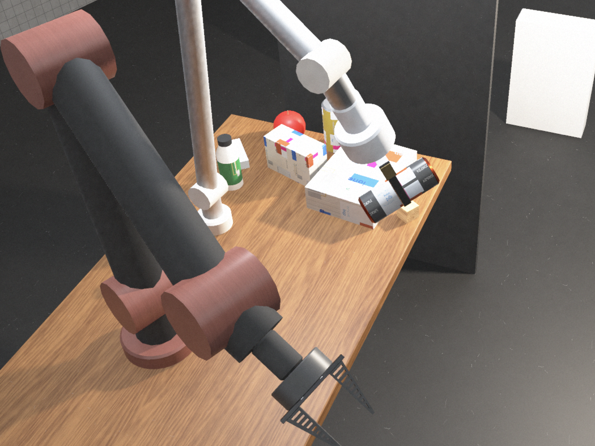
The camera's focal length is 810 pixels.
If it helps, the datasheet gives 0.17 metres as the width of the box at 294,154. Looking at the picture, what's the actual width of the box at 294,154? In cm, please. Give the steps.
Physical size = 17.0 cm, as given
So the width is 17.0 cm.
